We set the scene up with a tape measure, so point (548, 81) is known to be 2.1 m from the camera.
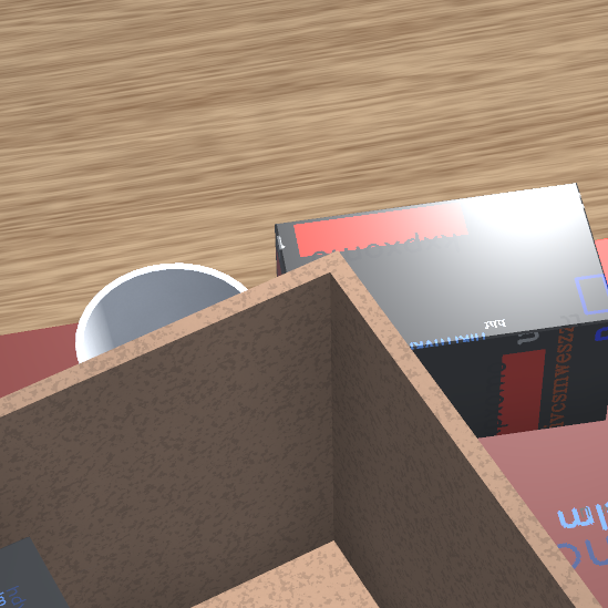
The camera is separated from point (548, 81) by 2.1 m.
